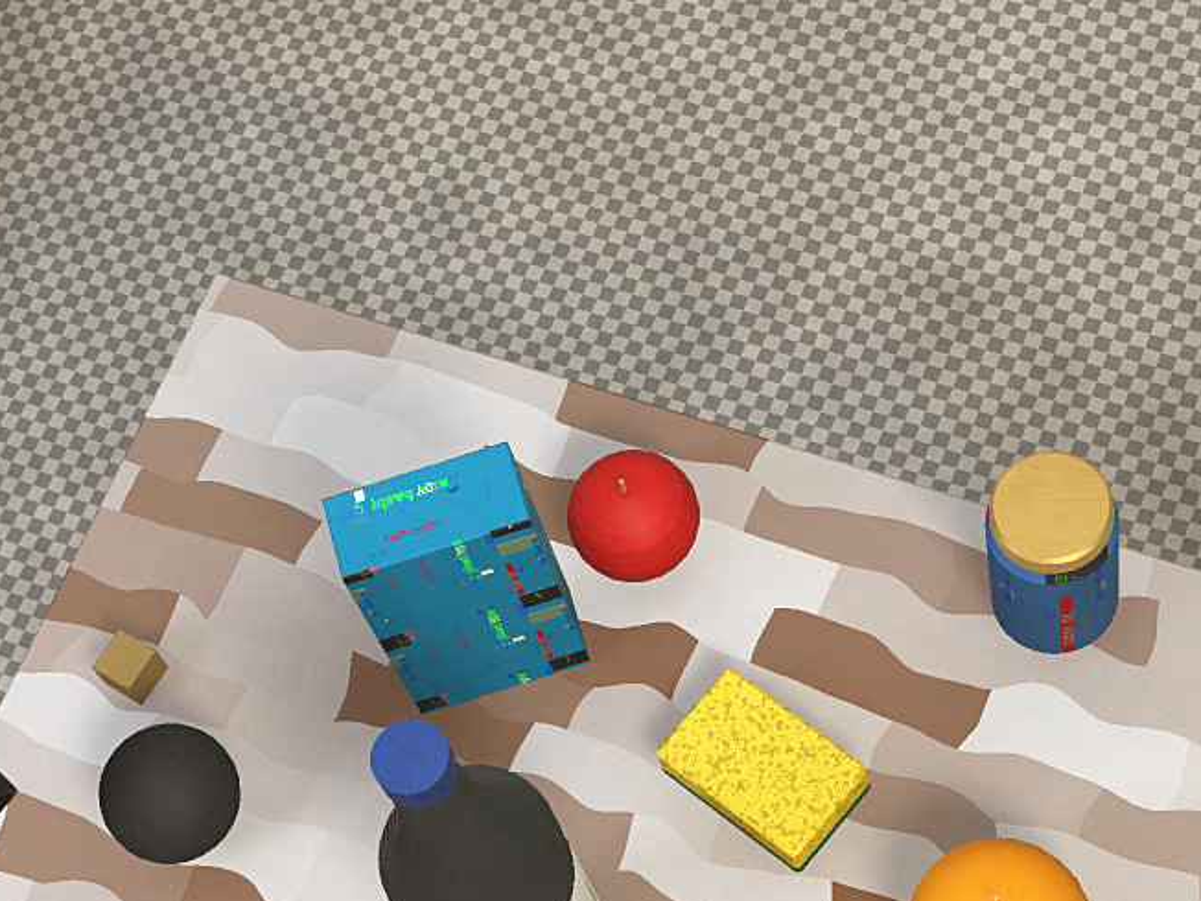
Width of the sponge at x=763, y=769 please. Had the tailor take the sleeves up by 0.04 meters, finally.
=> 0.06 meters
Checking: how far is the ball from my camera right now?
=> 1.38 meters
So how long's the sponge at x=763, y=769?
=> 0.09 meters
